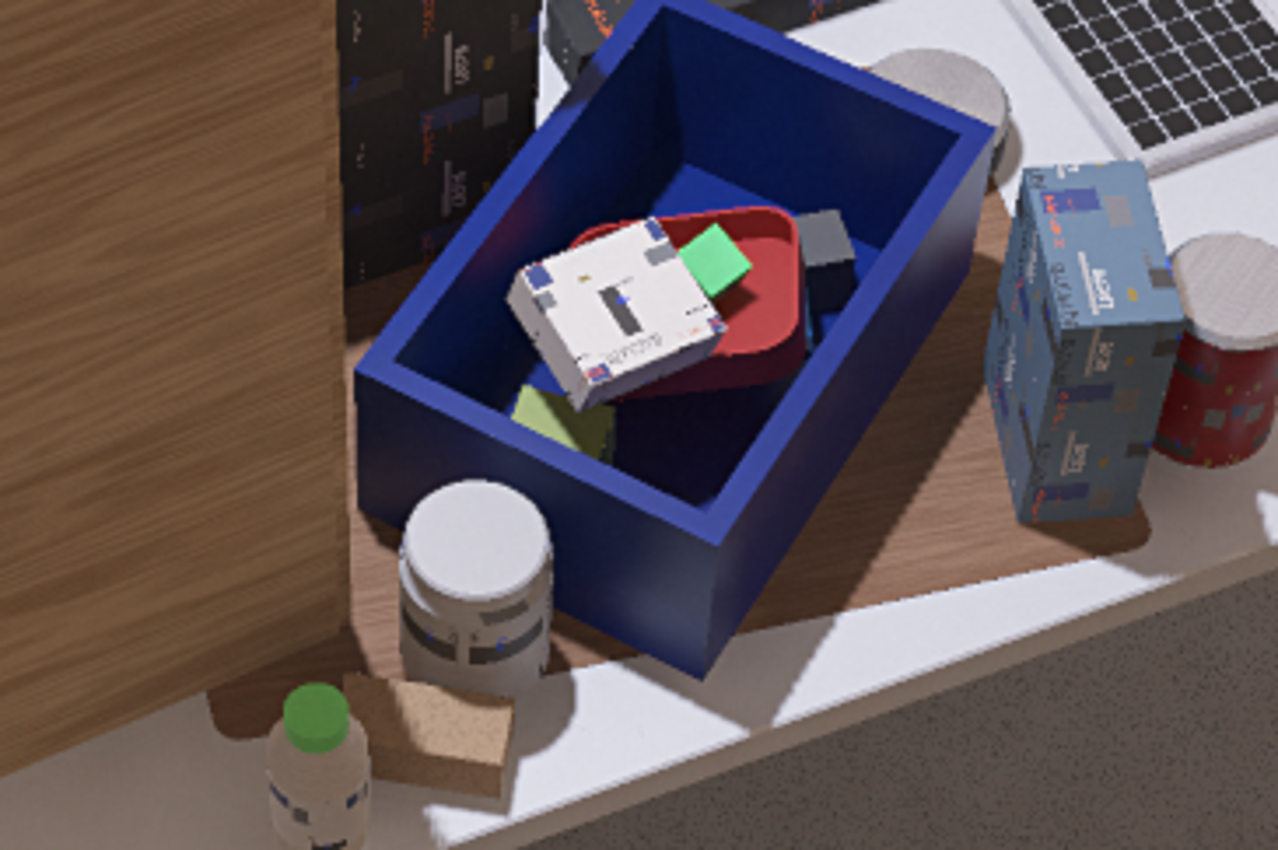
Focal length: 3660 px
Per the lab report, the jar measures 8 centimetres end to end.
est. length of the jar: 8 centimetres.
